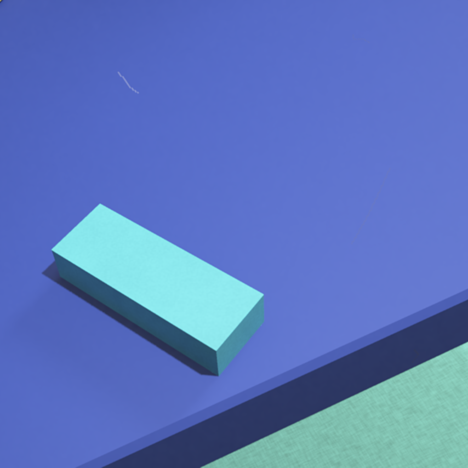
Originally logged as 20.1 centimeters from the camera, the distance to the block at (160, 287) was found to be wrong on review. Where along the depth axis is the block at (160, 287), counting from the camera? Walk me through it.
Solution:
Real span ≈ 2.4 cm
Edges: (134, 322), (180, 248)
Apparent span = √((180 - 134)² + (322 - 248)²) = 87 px
Focal length ≈ 830 px
Depth = focal length · real span / apparent span = 830 · 2.4 / 87 = 22.9 cm
